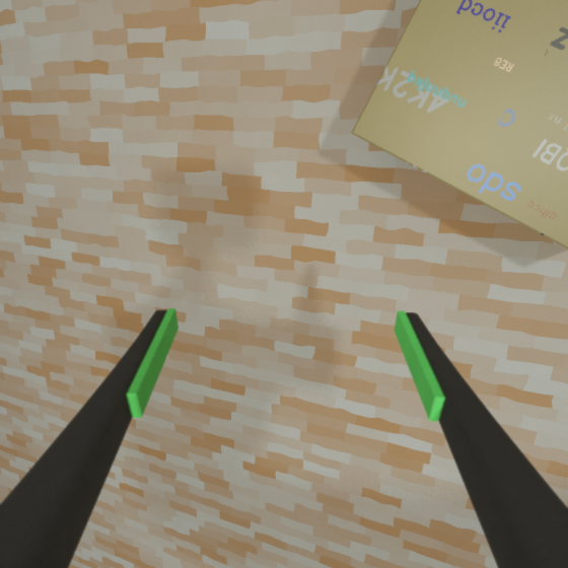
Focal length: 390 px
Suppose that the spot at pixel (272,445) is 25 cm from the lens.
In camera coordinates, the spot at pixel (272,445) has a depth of 25 cm.
